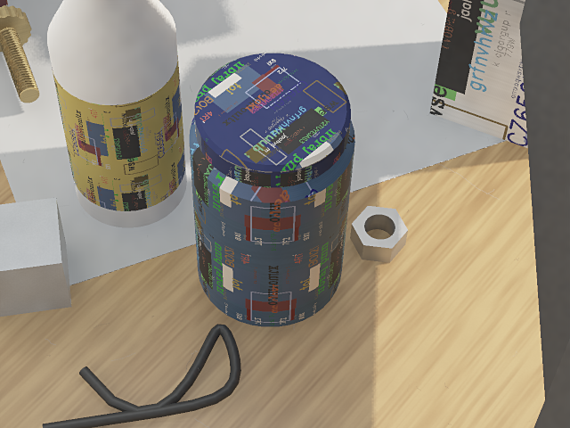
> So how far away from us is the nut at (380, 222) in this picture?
657 millimeters.
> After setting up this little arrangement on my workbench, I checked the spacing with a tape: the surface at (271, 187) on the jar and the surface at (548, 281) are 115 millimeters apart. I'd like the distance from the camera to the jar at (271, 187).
498 millimeters.
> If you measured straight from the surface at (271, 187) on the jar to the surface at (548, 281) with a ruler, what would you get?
115 millimeters.
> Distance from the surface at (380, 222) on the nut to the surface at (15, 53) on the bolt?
216 millimeters.
